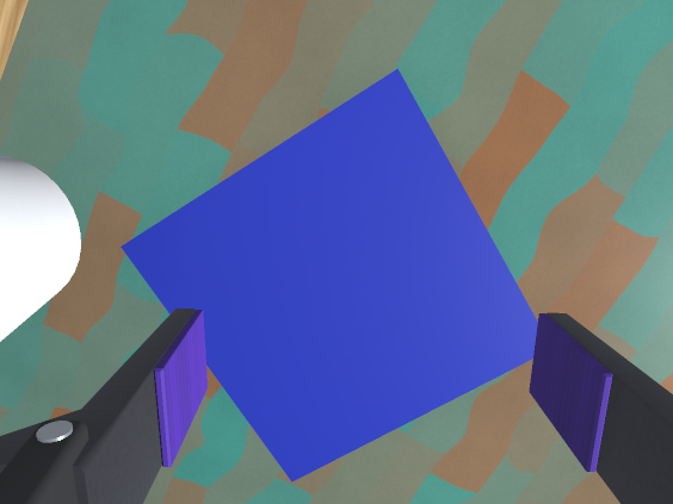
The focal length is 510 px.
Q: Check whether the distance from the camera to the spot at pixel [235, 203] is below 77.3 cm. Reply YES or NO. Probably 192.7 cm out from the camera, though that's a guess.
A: YES
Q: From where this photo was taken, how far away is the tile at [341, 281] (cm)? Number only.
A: 16.3
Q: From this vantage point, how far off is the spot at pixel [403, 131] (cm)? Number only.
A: 15.2
